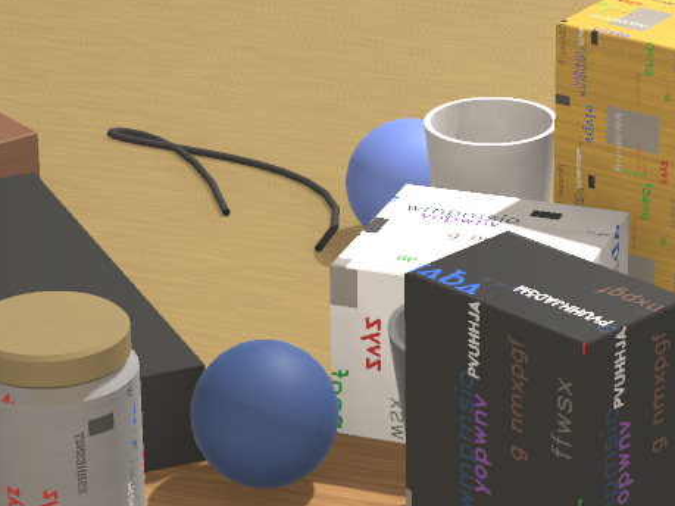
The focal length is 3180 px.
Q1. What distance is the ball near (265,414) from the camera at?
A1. 4.6 feet

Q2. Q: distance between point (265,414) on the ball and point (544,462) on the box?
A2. 0.7 feet

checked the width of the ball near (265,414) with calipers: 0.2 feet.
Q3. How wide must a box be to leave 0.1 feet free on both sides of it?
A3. 0.4 feet

